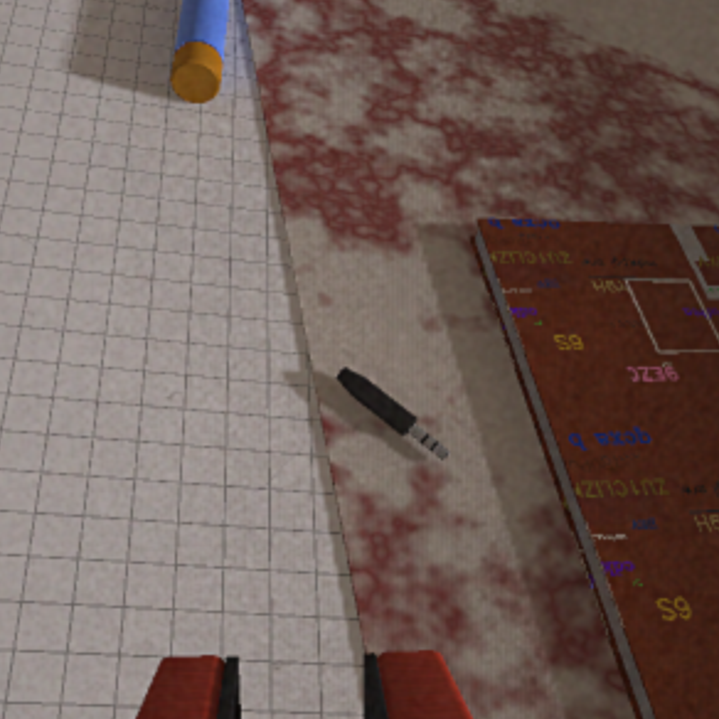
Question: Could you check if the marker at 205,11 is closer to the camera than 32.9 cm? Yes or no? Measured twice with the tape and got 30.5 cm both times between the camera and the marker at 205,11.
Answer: Yes

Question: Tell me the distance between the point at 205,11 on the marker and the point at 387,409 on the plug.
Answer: 15.8 cm

